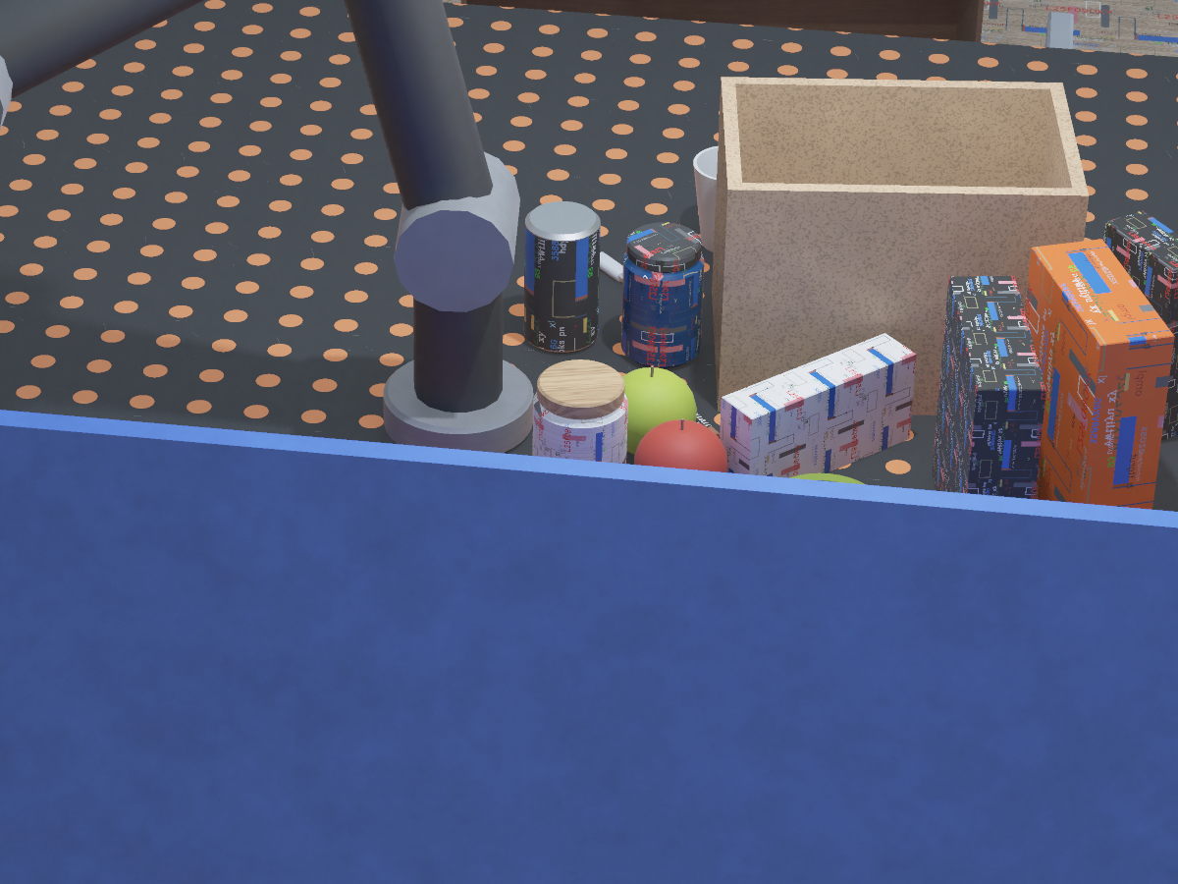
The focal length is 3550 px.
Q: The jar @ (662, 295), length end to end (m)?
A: 0.13 meters.
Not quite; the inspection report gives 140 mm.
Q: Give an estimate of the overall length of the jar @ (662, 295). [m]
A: It's 0.14 meters.
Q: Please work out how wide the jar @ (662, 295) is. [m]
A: 0.08 meters wide.
